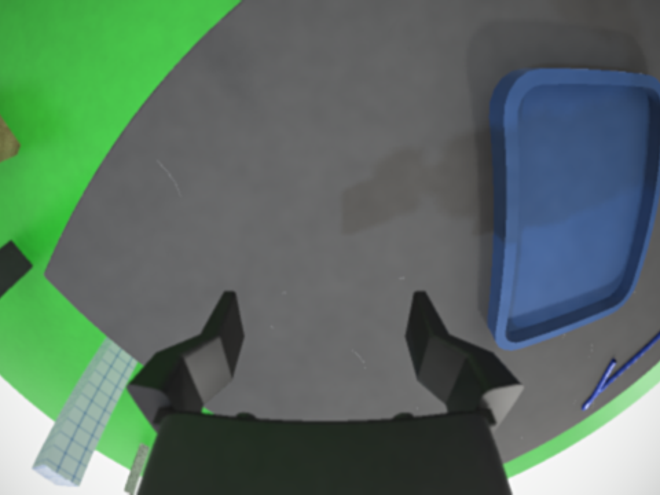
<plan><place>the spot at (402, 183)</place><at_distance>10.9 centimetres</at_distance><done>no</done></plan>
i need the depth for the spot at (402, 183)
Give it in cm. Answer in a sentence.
It's about 14.8 centimetres away.
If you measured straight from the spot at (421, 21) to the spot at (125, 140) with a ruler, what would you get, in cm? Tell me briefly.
approx 15.3 centimetres
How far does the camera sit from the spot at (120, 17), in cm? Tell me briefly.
74.9 centimetres.
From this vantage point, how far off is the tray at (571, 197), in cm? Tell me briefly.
Depth: 14.7 centimetres.
